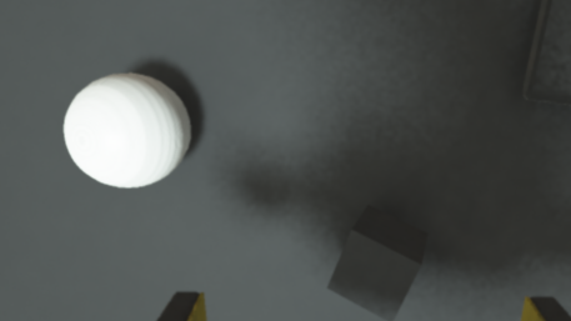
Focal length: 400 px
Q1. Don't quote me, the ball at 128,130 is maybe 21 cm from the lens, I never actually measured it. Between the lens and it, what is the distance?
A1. 15.8 cm.

